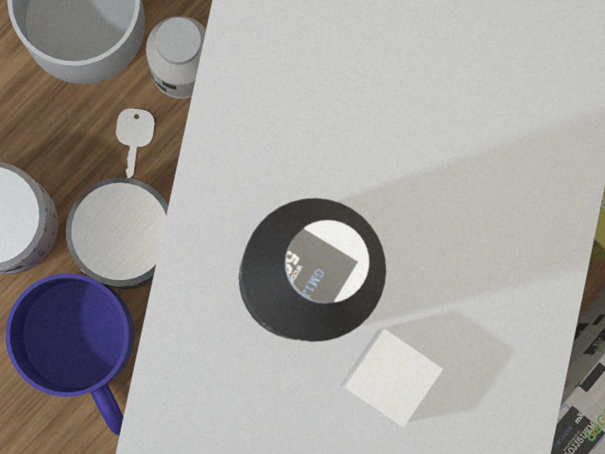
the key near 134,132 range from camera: 54 in
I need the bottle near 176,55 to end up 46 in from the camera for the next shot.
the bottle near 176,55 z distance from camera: 49 in
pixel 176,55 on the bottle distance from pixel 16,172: 5 in
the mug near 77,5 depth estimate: 54 in
